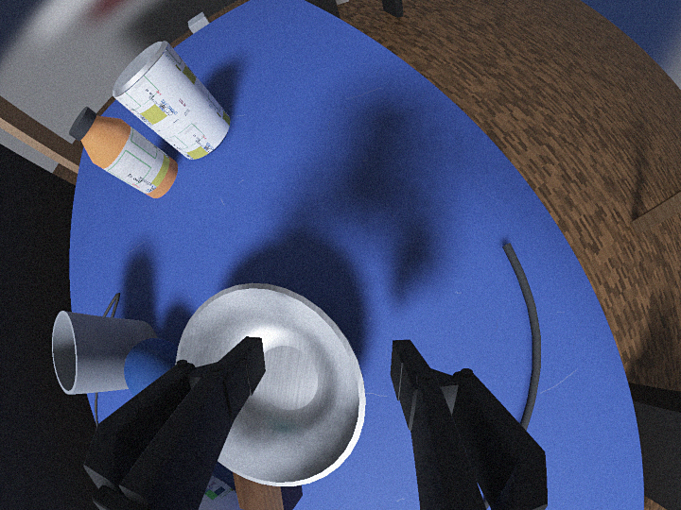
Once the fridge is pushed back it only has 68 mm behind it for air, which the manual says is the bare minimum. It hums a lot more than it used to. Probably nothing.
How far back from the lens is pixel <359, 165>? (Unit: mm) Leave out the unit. 206
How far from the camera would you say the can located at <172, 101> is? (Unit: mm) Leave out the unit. 172
